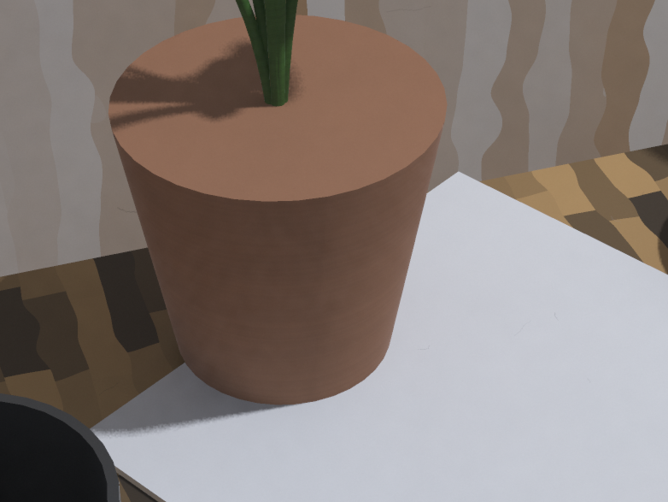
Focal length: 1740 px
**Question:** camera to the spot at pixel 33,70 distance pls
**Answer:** 79.7 cm

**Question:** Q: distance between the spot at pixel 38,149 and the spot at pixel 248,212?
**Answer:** 30.8 cm

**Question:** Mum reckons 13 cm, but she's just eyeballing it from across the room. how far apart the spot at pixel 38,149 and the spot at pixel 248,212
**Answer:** 30.8 cm

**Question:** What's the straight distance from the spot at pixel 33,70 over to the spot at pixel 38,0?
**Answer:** 3.6 cm

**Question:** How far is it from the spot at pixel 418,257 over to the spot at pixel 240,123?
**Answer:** 13.2 cm

